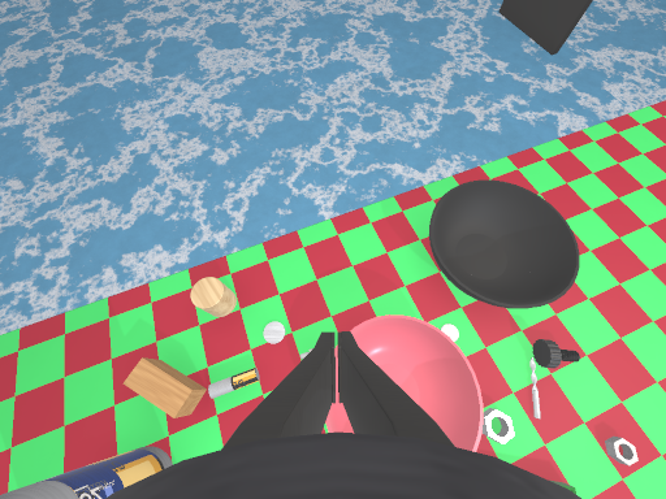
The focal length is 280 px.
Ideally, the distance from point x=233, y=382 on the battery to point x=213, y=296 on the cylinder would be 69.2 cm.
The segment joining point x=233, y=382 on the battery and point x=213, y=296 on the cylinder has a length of 9.1 cm.
